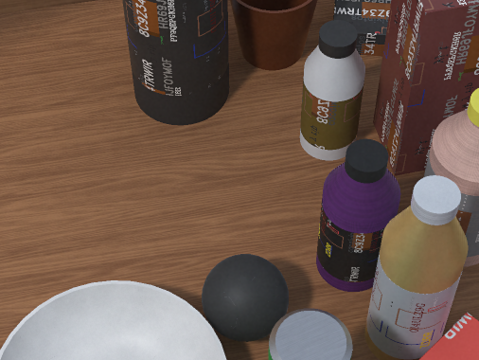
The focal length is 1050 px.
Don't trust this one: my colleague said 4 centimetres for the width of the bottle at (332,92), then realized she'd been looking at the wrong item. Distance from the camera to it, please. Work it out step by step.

Actual size ≈ 4.8 cm
Edge pixels: (303, 87), (362, 92)
Apparent size = √((362 − 303)² + (92 − 87)²) = 59 px
Depth = focal length × actual size ÷ apparent size = 1050 × 4.8 ÷ 59 = 85.4 cm
